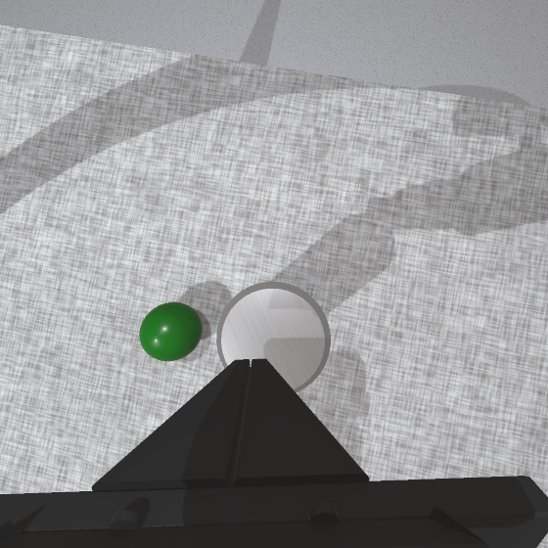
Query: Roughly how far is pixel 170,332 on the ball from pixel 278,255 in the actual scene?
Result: 13 cm.
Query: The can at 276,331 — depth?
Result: 12.7 cm.
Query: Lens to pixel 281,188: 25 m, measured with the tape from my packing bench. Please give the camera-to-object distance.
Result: Roughly 25.4 cm. The 25 m figure must have the wrong number or unit.
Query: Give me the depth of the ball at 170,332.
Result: 20 cm.
